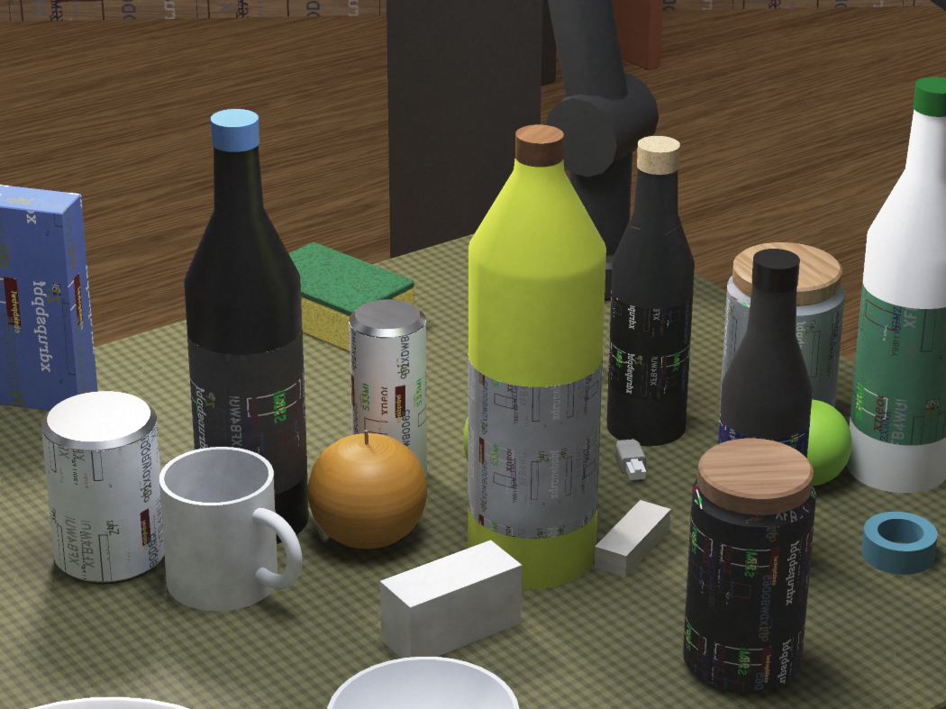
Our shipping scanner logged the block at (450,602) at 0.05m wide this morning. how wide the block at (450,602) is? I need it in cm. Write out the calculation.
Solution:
Actual size ≈ 5.0 cm (given)
There's nothing to calculate: the width is 5.0 cm.
